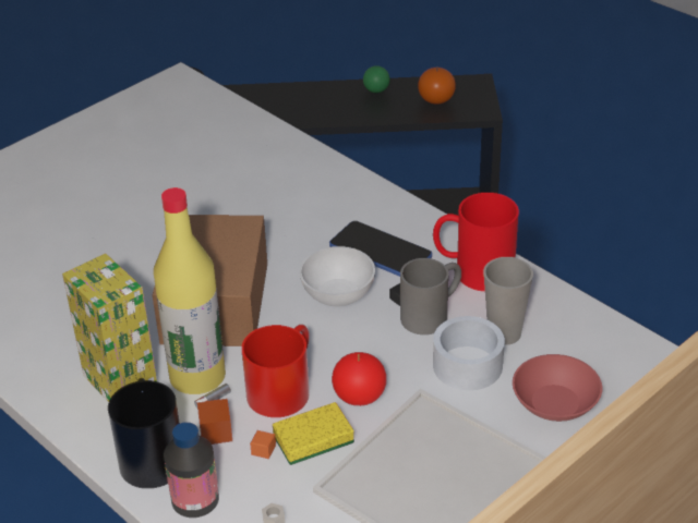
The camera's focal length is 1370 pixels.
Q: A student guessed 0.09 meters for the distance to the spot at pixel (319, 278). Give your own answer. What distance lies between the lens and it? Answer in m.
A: Around 1.97 meters.
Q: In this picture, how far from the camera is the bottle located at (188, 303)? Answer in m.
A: Around 1.71 meters.
